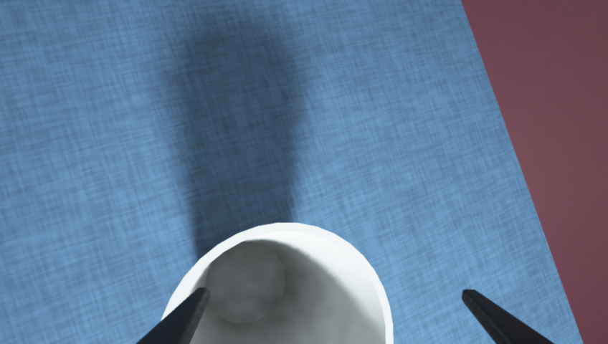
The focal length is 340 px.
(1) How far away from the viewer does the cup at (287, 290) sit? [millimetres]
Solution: about 217 millimeters
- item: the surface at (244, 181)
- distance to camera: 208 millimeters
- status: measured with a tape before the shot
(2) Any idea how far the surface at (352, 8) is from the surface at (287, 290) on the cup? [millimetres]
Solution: about 201 millimeters
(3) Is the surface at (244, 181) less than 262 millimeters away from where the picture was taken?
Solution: yes
